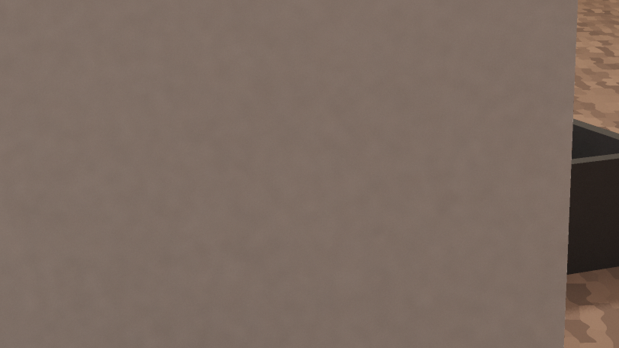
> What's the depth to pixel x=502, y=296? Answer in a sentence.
The distance between the lens and pixel x=502, y=296 is 41.2 centimeters.
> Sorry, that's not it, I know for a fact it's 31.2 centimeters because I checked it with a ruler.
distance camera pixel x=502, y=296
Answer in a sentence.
The distance from the camera to pixel x=502, y=296 is 31.2 centimeters.
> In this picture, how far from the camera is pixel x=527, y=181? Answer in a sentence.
Measured from the camera, pixel x=527, y=181 is 30.7 centimeters away.
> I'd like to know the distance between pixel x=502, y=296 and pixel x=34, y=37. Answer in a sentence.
The Euclidean distance from pixel x=502, y=296 to pixel x=34, y=37 measures 11.4 centimeters.
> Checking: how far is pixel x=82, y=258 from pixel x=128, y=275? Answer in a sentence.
The segment joining pixel x=82, y=258 and pixel x=128, y=275 has a length of 1 centimeter.
